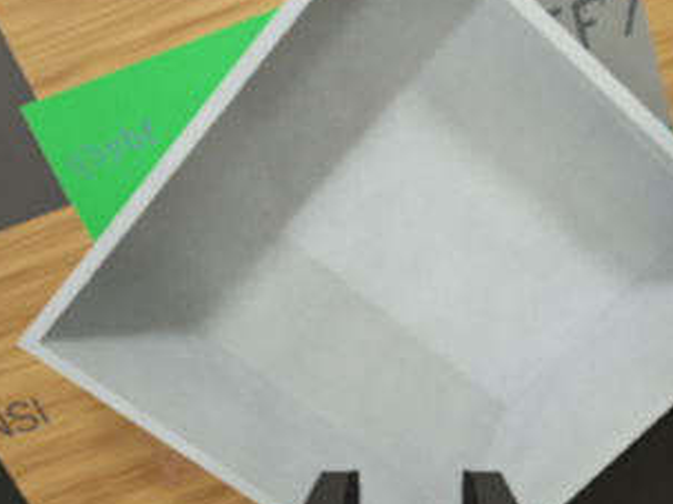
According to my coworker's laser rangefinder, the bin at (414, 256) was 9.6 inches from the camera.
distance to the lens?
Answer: 9.6 inches
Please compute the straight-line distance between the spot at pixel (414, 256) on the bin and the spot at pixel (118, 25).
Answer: roughly 4 inches
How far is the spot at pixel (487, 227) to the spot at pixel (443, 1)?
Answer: roughly 2.5 inches
